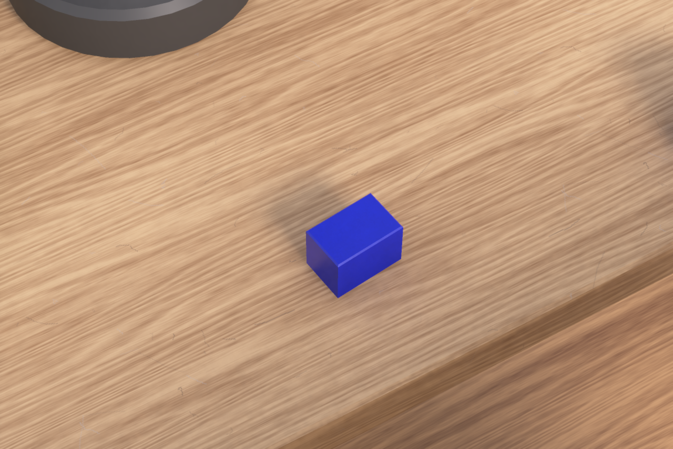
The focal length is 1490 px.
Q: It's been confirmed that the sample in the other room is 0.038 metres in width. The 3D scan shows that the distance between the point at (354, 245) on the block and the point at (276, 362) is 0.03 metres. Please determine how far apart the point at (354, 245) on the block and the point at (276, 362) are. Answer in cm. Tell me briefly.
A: 3 centimetres
